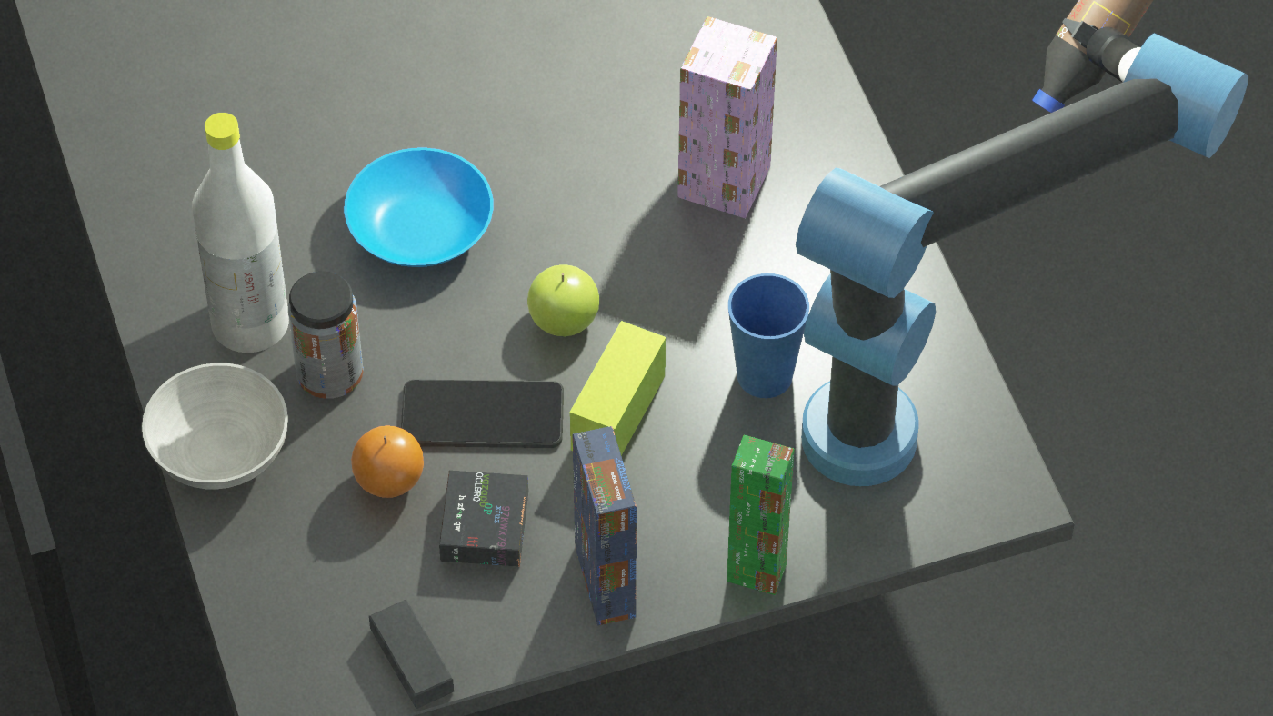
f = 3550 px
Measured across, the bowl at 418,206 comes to 15 cm.
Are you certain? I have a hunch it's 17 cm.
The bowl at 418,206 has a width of 15 cm.
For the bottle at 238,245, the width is 7 cm.
